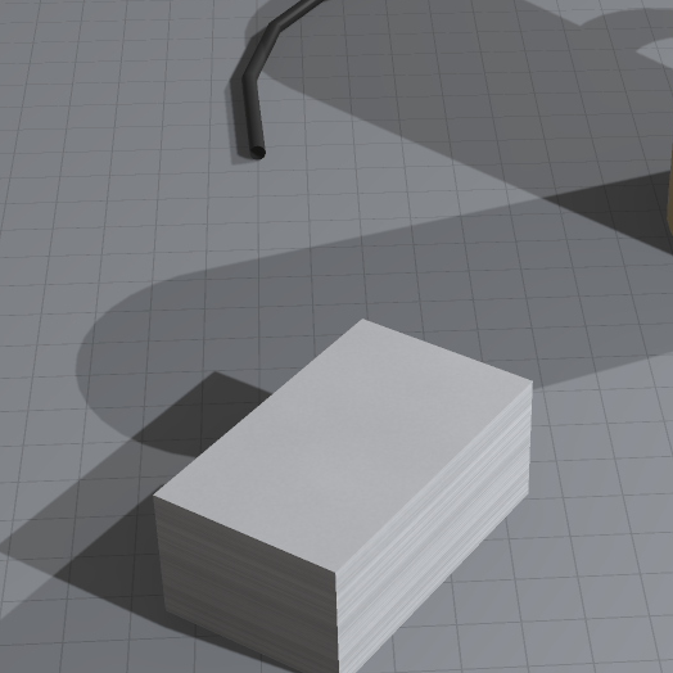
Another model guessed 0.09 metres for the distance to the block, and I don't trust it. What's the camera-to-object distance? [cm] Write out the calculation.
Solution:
Actual span ≈ 4.8 cm
Edge pixels: (257, 407), (440, 584)
Span in the image = √((440 − 257)² + (584 − 407)²) = 255 px
Focal length ≈ 2080 px
Distance from the camera = focal length × actual span ÷ span in the image = 2080 × 4.8 ÷ 255 = 39.2 cm
